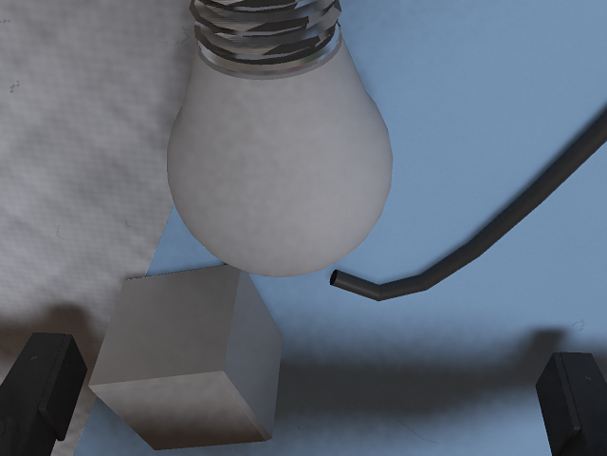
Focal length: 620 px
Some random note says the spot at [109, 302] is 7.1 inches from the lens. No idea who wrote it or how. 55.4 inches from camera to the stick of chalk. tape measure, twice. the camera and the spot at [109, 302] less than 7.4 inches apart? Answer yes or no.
yes
